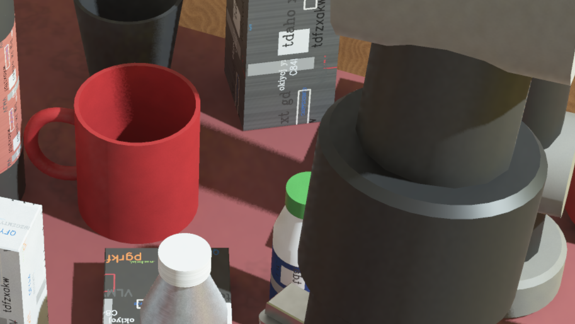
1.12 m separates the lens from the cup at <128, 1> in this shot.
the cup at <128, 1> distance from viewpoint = 1.12 m
